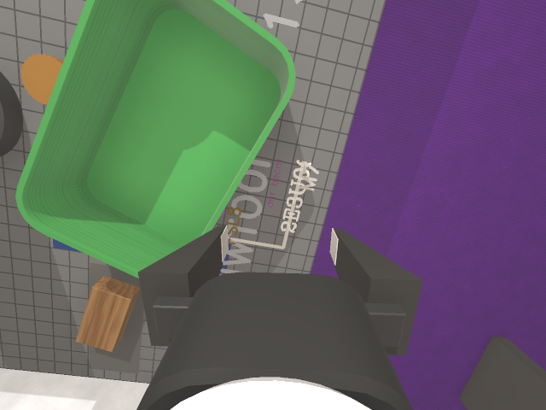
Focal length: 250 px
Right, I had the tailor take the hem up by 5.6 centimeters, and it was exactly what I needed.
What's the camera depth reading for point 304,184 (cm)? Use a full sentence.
Relative to the camera, point 304,184 sits at a depth of 24.6 cm.
